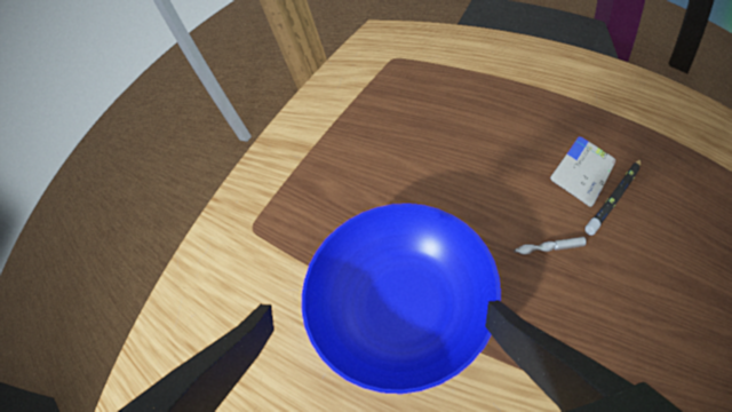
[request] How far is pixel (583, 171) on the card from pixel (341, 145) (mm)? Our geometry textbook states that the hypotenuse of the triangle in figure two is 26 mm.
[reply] 283 mm
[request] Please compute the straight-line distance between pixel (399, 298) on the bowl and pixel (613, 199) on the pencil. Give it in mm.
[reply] 235 mm
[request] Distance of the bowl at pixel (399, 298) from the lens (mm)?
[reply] 249 mm
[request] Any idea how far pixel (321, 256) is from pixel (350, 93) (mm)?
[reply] 272 mm
